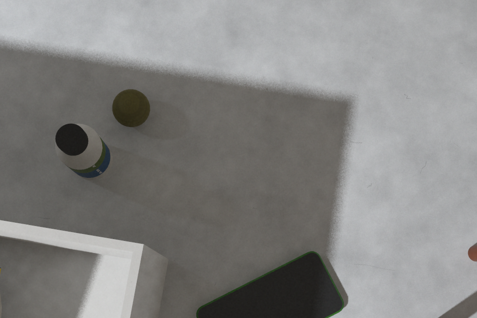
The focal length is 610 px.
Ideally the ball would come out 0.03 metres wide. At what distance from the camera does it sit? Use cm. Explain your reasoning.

True size: about 4.2 cm
Opposite edges: (112, 108), (150, 108)
Apparent size = 150 - 112 = 38 px
Depth = focal length * true size / apparent size = 610 * 4.2 / 38 = 67.4 cm
